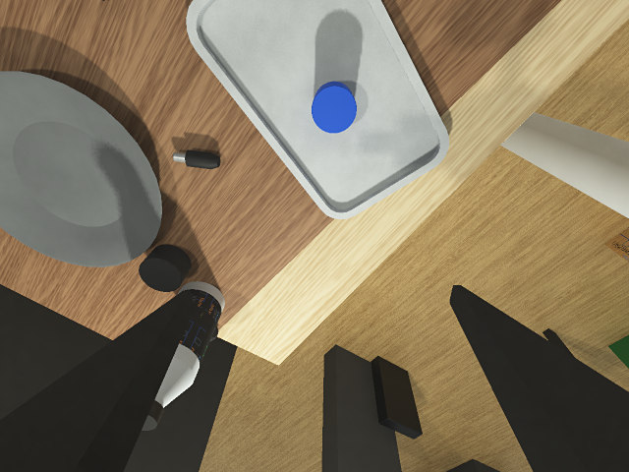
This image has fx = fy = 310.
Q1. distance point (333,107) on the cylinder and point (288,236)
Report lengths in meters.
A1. 0.155

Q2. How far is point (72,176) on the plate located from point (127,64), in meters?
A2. 0.135

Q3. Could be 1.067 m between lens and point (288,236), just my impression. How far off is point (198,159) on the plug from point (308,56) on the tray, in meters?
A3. 0.135

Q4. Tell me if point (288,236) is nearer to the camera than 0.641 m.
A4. yep

